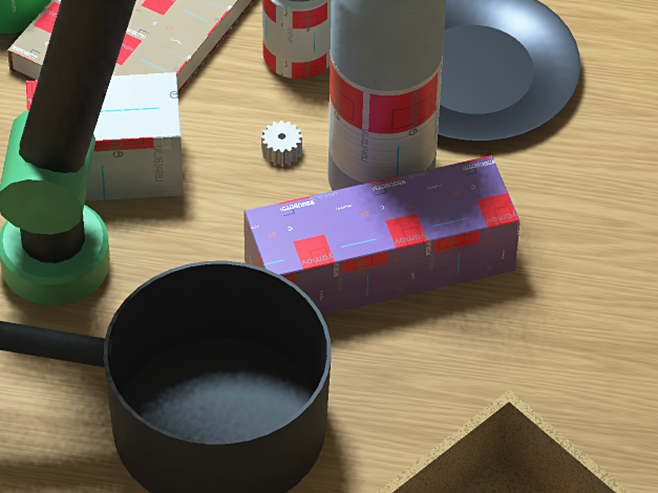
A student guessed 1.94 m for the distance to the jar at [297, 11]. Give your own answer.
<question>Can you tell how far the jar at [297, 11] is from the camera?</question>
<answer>approximately 2.46 m</answer>
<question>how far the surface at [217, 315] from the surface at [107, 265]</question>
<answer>approximately 0.11 m</answer>
